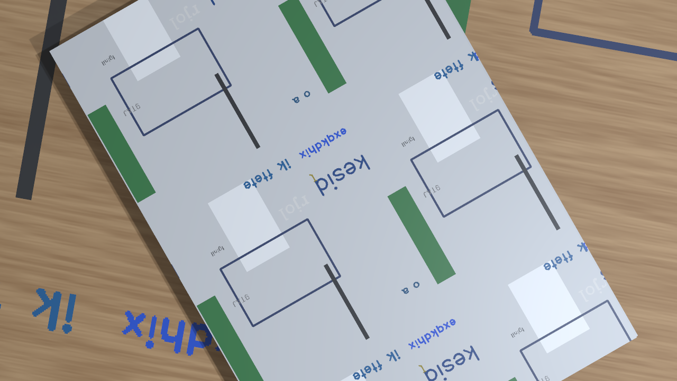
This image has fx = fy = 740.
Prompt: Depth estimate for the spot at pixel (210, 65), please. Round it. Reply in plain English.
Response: The depth is 30 cm.

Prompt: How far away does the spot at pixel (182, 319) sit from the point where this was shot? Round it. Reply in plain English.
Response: Around 32 cm.

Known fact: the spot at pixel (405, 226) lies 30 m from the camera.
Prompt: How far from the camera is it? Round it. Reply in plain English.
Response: Roughly 30 cm. The 30 m figure must have the wrong number or unit.

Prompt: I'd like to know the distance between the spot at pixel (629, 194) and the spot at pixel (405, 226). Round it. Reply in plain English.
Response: They're about 10 cm apart.

